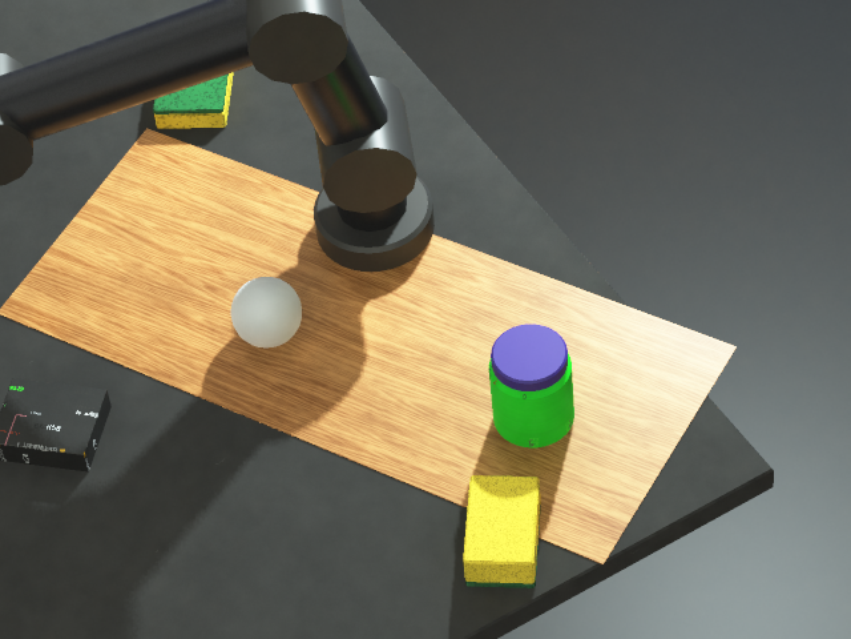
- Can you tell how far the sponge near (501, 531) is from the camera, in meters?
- 2.37 metres
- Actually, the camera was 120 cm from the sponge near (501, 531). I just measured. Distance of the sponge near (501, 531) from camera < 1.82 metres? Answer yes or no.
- yes
